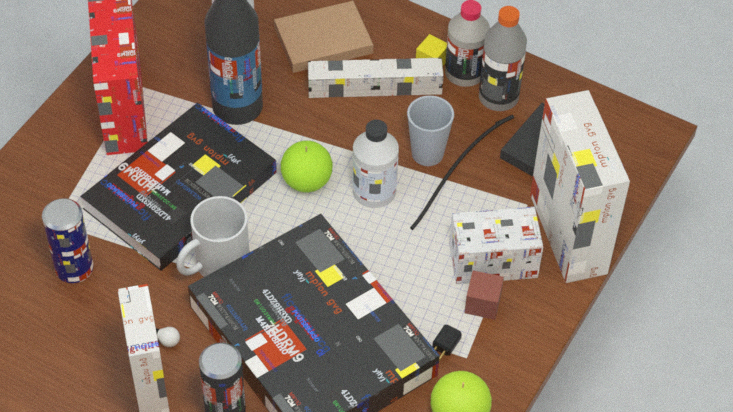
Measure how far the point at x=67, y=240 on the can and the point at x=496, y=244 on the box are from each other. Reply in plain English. Estimated: 1.9 feet.
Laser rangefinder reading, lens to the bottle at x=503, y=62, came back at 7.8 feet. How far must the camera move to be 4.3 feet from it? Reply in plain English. Going by the figure you gave, it's 3.5 feet.
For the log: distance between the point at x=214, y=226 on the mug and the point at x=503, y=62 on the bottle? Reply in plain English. I get 1.6 feet.
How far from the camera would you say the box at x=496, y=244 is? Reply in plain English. 7.3 feet from the camera.
